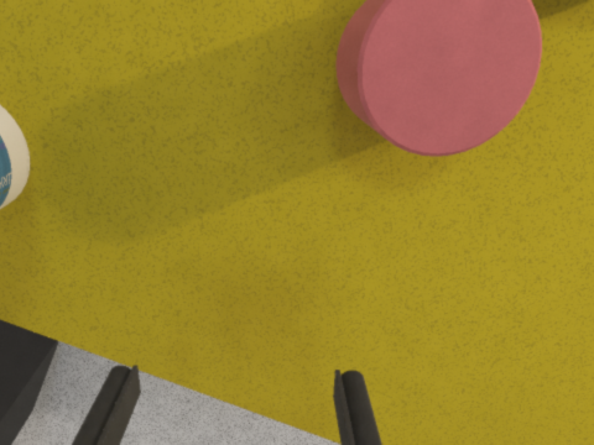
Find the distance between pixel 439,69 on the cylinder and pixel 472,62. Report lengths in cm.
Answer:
Roughly 1 centimetre
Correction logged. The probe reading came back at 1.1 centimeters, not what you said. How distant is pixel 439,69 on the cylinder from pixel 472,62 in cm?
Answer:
1.1 centimetres
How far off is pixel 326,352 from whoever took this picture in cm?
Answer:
Roughly 26.5 centimetres
